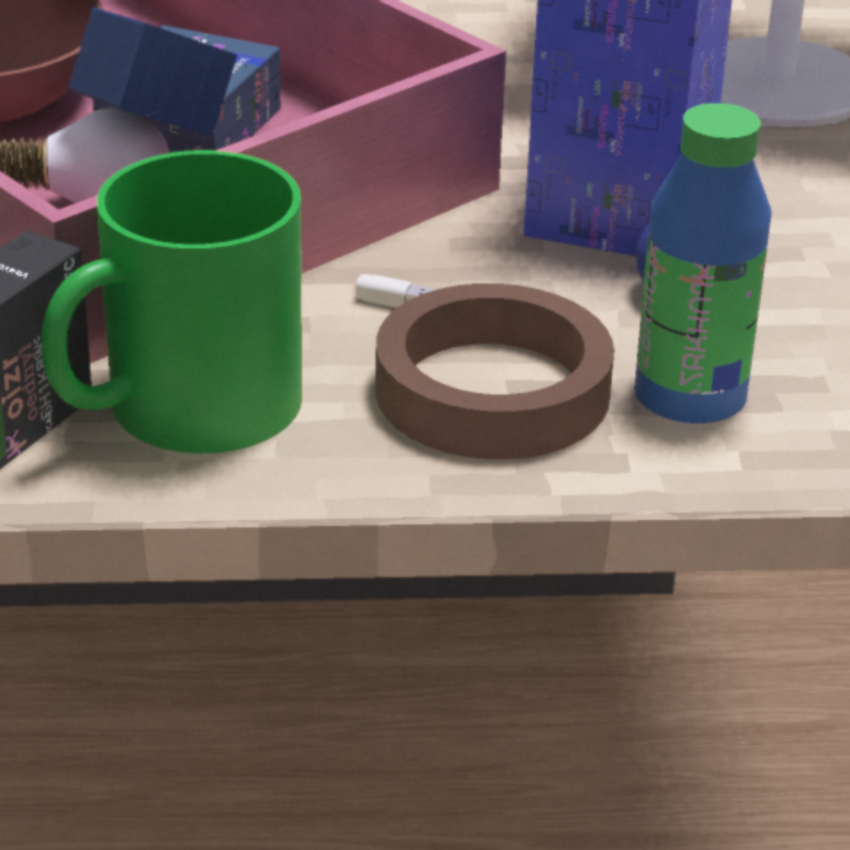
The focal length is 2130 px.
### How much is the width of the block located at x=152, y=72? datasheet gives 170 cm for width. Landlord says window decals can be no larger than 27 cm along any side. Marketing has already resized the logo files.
170 cm can't be right. It looks like about 4 cm.

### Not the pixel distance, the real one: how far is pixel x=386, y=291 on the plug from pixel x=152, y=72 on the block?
15 cm

